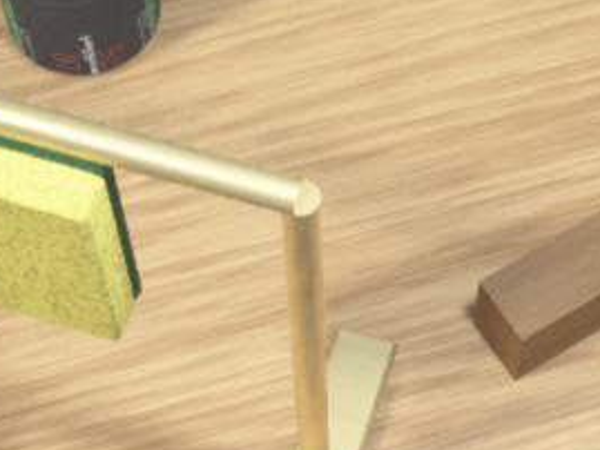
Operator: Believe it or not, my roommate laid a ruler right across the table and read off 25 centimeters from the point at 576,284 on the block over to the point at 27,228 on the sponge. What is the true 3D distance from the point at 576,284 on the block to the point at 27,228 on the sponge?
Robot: 25 centimeters.
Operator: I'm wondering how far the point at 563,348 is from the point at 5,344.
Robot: 21.4 centimeters.
